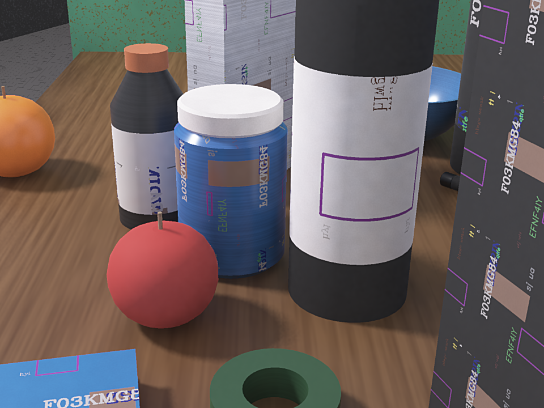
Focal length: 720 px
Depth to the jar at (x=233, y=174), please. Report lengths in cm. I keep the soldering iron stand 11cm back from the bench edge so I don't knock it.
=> 43.7cm
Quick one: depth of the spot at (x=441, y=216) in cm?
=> 56.4cm
